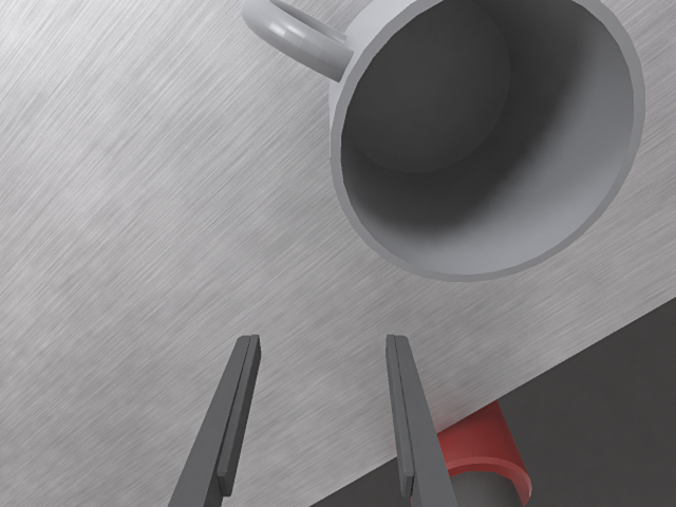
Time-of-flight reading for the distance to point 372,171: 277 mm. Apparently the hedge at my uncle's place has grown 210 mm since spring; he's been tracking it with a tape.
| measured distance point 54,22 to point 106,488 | 427 mm |
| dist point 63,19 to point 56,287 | 190 mm |
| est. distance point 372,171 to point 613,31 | 146 mm |
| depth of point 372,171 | 277 mm |
